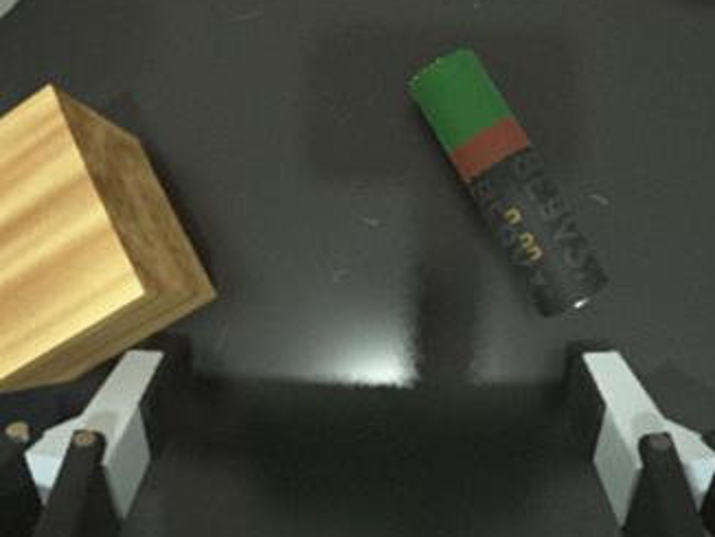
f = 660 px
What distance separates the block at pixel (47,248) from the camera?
approx. 12.1cm
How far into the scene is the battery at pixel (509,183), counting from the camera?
approx. 14.6cm
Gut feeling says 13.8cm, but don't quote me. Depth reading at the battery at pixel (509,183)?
approx. 14.6cm
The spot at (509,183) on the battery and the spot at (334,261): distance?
approx. 4.8cm
